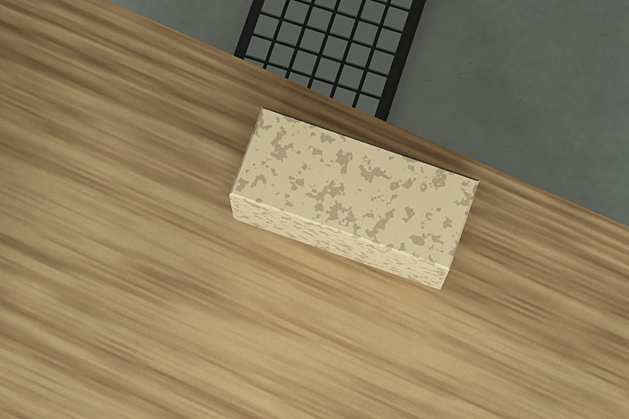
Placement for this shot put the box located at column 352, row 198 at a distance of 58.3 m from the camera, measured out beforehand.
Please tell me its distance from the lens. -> I think there's been a mix-up: it looks like 58.3 centimetres, not 58.3 m.
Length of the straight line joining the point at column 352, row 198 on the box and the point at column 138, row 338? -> 10.1 centimetres
